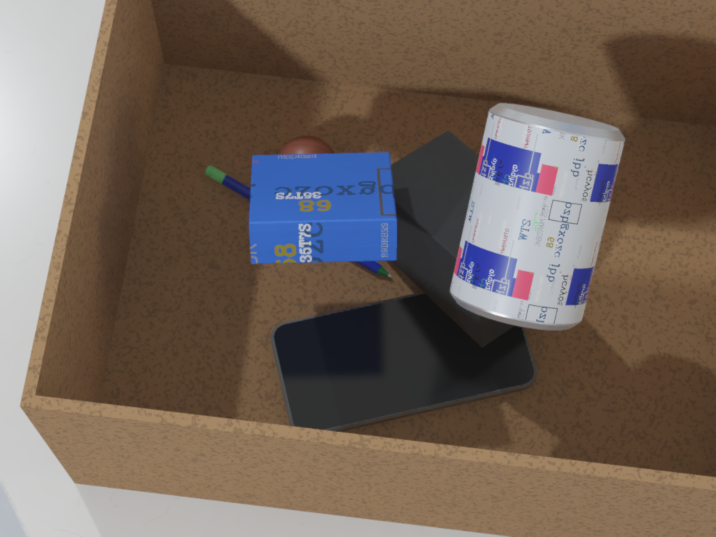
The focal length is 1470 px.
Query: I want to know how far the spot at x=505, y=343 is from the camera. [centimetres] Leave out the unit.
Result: 92.7
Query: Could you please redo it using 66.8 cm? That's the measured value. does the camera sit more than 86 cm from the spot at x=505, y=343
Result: no
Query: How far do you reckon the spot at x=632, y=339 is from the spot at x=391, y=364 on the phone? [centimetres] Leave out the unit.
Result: 11.2
